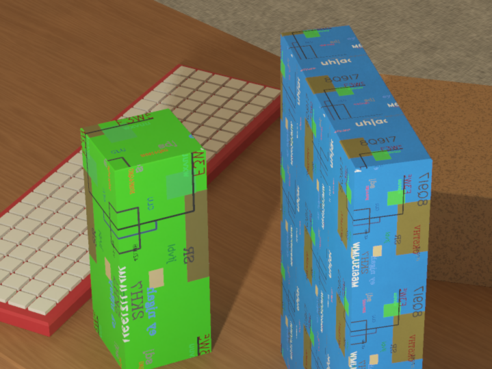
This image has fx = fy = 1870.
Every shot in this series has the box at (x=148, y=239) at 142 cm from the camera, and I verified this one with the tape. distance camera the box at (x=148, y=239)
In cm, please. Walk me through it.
Depth ~ 142.0 cm (from the question)
So the depth is 142.0 cm.
